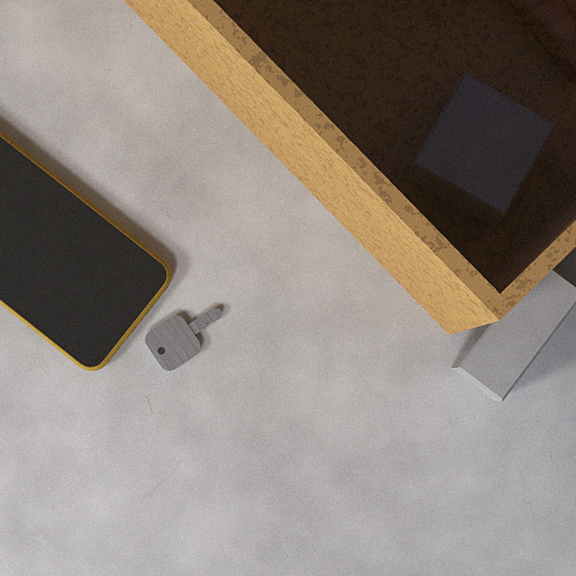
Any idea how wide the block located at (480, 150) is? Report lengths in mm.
Approximately 52 mm.
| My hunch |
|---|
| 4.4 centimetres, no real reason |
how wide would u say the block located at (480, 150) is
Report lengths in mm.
That'd be about 52 mm.
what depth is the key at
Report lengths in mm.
About 812 mm.
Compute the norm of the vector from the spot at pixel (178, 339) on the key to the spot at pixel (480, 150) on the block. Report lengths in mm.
roughly 187 mm
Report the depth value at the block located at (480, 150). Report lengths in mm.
764 mm or so.
